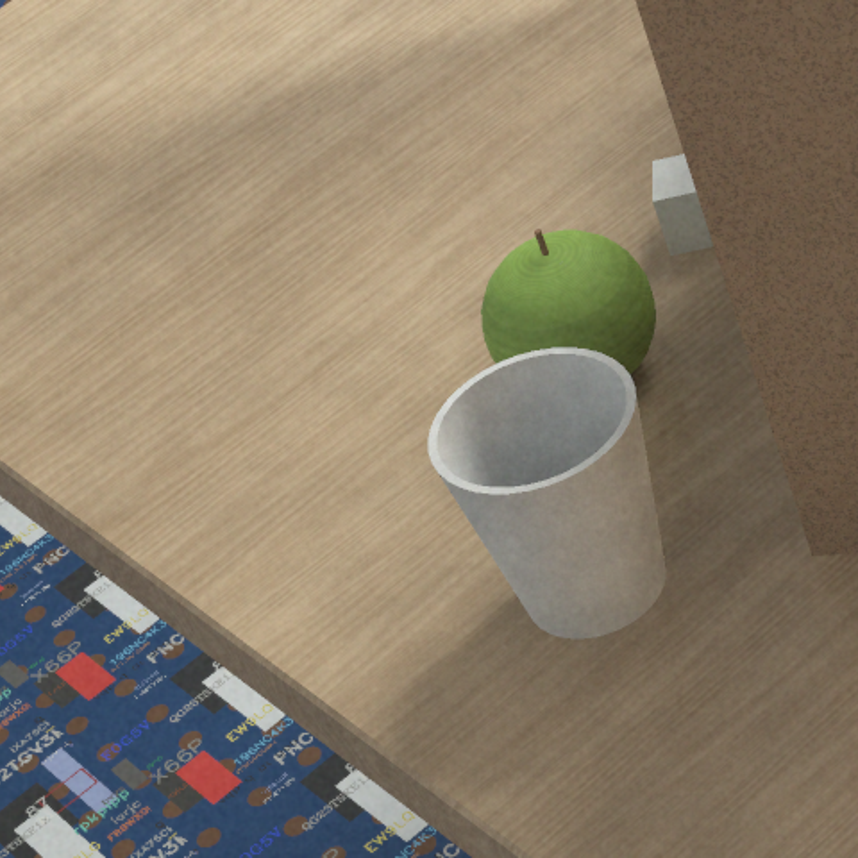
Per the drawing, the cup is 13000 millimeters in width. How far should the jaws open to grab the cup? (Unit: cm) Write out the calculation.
13000 millimeters can't be right, so I'll go by the picture.
Depth ≈ 89.5 cm
Opposite edges: (464, 511), (649, 479)
Size in the image = √((649 − 464)² + (511 − 479)²) = 188 px
Focal length ≈ 2840 px
Physical size = depth × size in the image / focal length = 89.5 × 188 / 2840 = 5.9 cm
